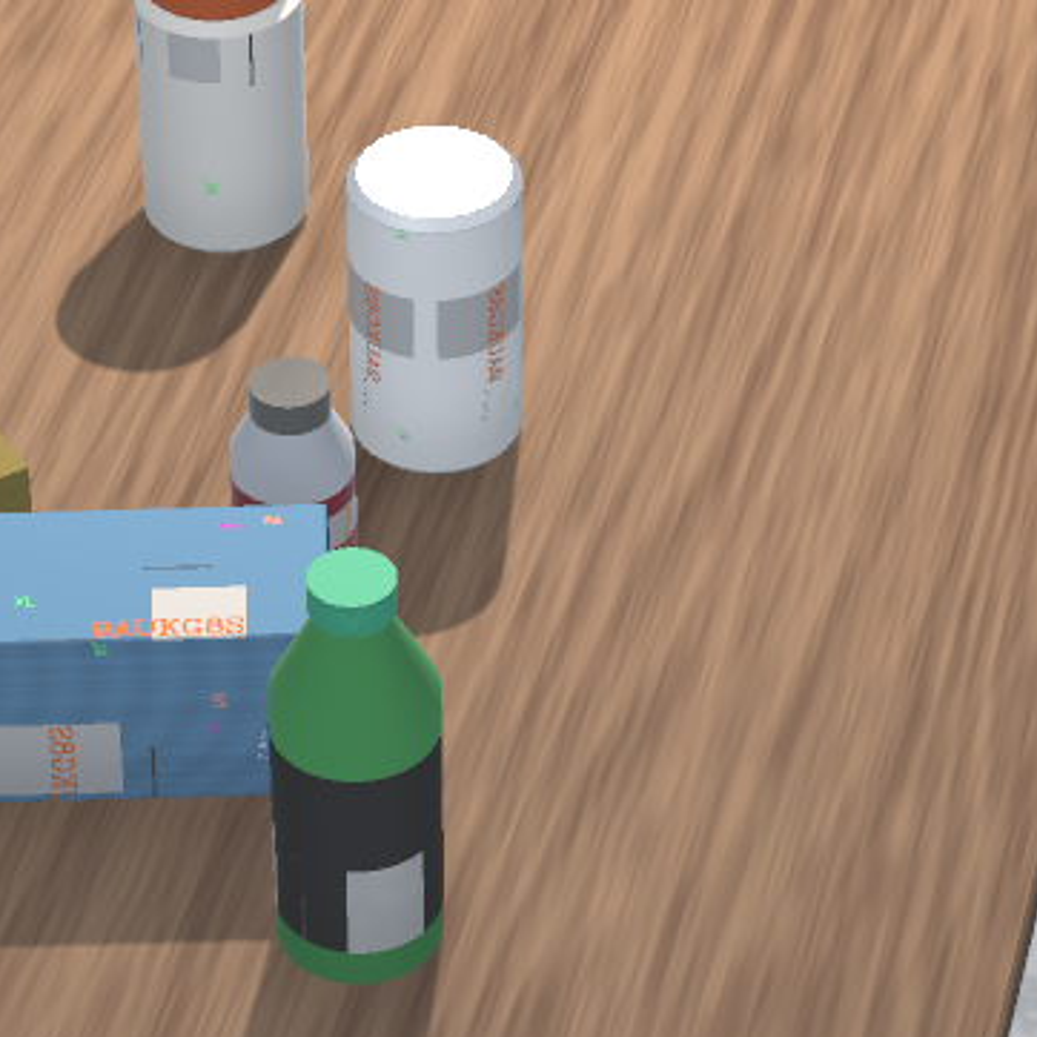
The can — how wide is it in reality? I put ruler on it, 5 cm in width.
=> 5 cm
